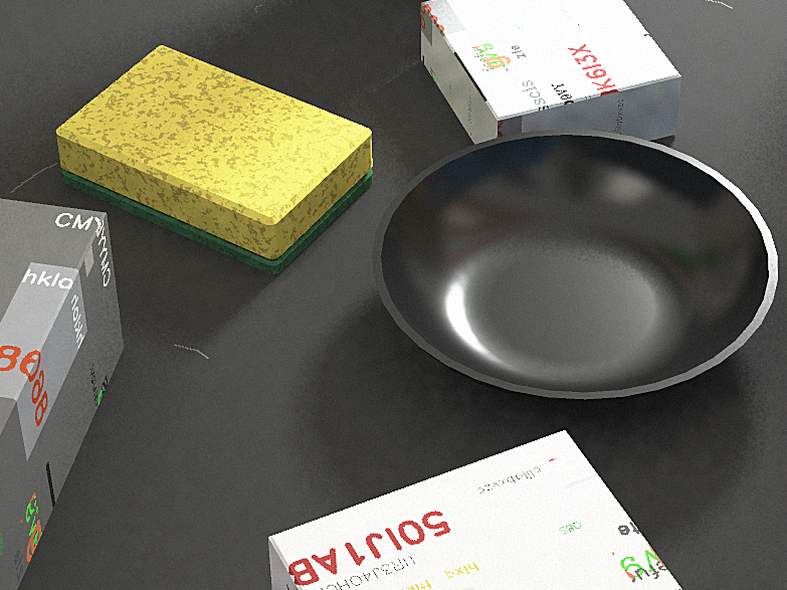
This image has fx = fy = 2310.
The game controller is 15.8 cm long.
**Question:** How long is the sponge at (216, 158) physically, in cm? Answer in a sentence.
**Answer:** It measures roughly 9.9 cm.

